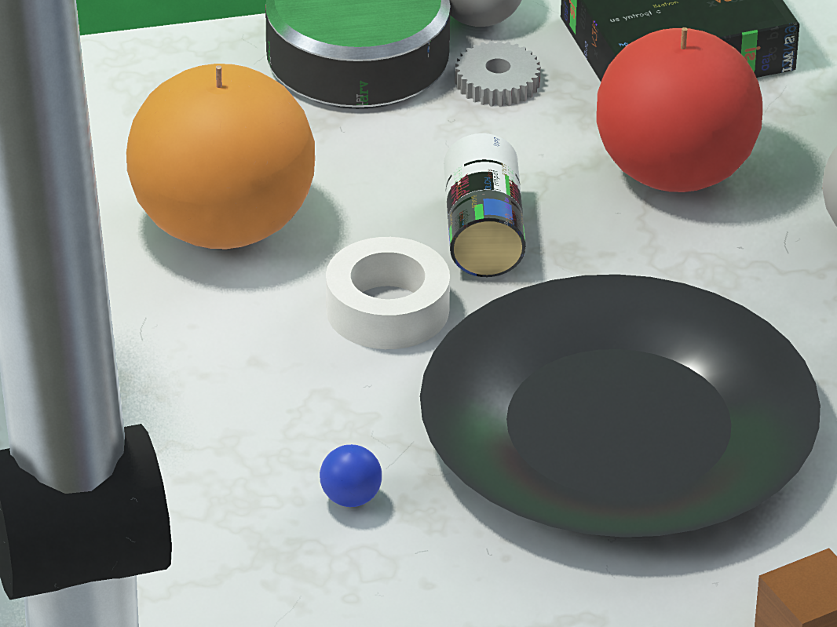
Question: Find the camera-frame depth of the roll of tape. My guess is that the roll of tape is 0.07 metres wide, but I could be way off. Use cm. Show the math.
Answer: Real span ≈ 5.2 cm
Edge pixels: (326, 293), (449, 293)
Span in the image = 449 − 326 = 123 px
Focal length ≈ 4050 px
Depth = focal length × real span / span in the image = 4050 × 5.2 / 123 = 171.2 cm
